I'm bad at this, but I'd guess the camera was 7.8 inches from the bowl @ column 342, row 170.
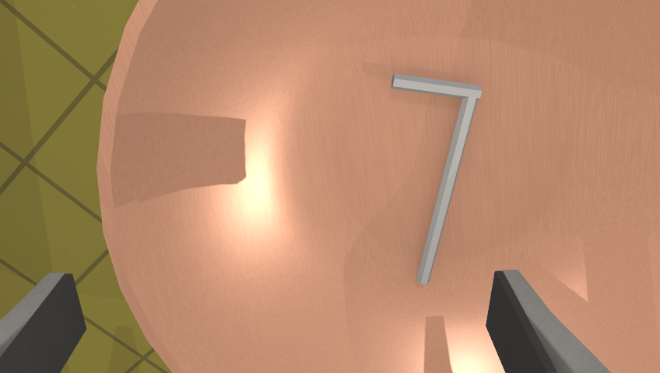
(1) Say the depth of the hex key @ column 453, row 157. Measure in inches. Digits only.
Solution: 6.4
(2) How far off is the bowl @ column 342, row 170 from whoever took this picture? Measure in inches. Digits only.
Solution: 6.7
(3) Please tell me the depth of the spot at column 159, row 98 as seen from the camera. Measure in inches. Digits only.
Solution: 4.8
